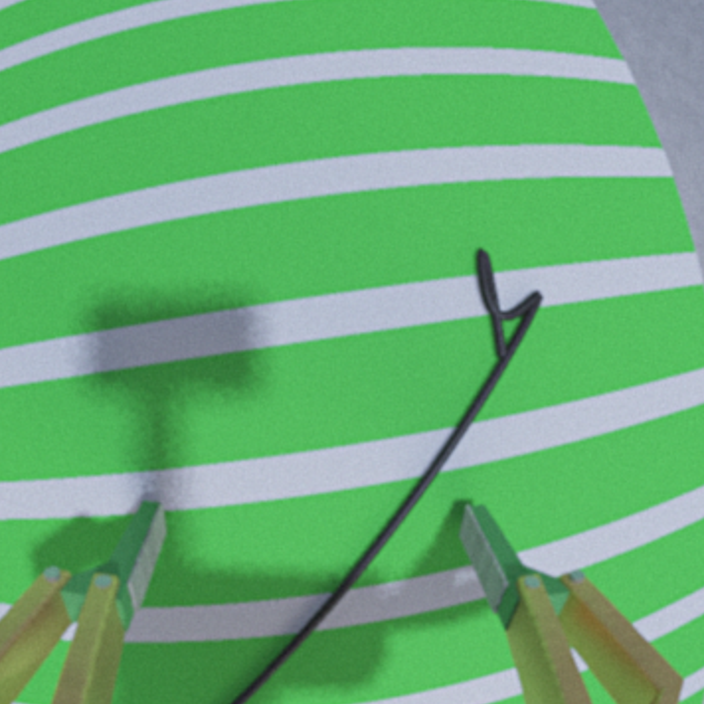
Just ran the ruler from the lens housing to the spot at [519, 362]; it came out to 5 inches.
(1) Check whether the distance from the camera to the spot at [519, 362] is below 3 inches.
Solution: Nope.
